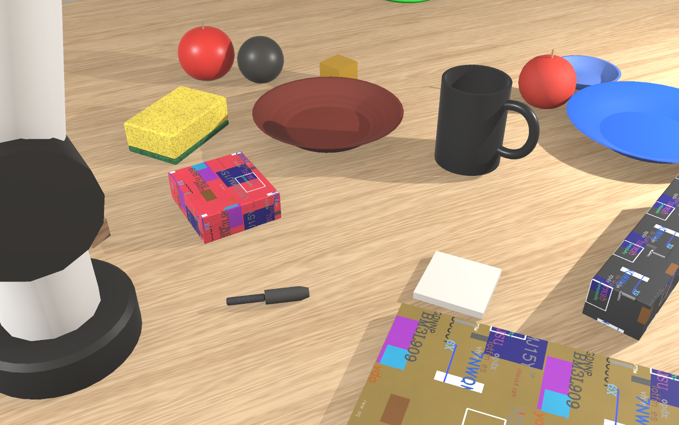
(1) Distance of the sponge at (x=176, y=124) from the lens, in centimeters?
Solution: 71.2
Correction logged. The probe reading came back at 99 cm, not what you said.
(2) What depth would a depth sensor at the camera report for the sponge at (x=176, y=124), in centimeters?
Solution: 99
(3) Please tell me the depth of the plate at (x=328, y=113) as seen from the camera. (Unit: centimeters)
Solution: 110.4
